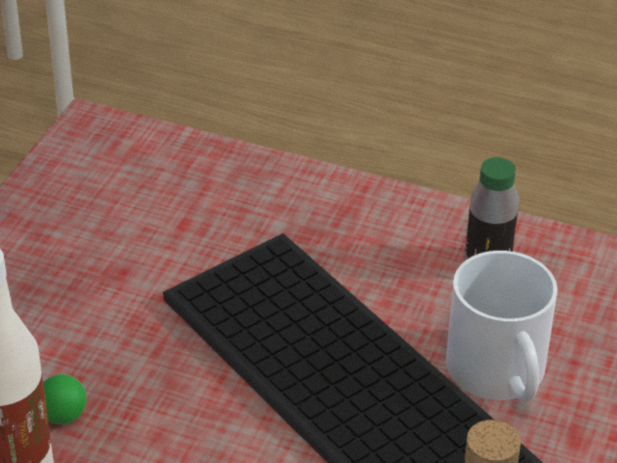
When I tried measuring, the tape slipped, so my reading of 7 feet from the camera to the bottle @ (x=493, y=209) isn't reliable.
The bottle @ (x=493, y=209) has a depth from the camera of 5 feet.
